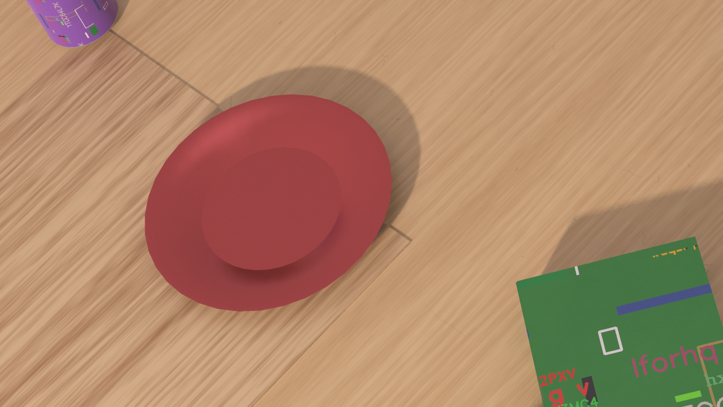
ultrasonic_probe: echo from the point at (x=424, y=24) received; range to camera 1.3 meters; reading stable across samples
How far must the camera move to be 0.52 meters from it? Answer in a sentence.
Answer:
It works out to 0.78 meters.
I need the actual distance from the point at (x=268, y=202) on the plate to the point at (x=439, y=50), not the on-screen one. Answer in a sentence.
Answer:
I get 0.18 meters.
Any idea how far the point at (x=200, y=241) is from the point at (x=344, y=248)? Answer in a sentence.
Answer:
It comes to 0.115 meters.
